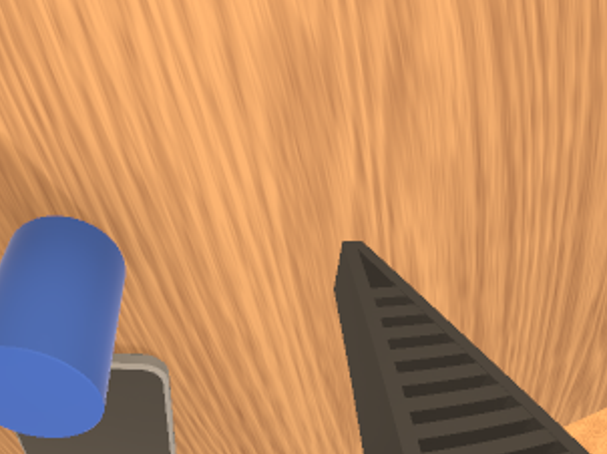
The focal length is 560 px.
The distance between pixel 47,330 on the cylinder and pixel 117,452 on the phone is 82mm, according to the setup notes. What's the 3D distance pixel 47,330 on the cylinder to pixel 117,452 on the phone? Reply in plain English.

You said it's 82mm.

